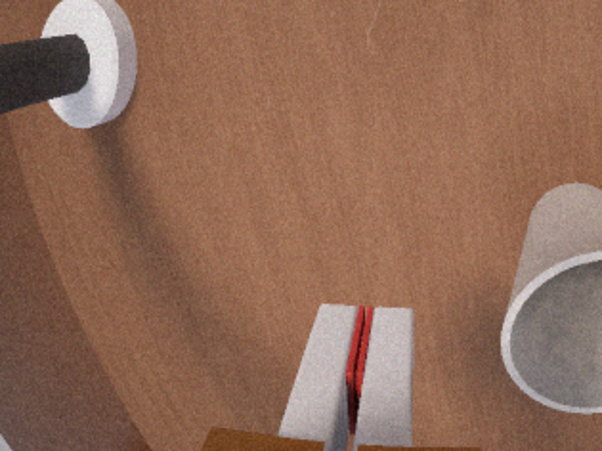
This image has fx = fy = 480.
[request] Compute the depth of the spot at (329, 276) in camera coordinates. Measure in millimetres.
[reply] 286 mm
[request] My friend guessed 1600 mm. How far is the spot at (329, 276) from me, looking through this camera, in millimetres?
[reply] 286 mm
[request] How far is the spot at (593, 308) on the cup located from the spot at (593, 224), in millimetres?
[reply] 64 mm
